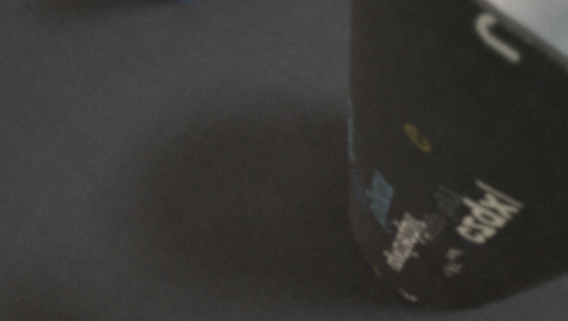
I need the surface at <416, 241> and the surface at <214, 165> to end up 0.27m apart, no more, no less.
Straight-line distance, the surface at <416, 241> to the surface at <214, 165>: 0.09m.
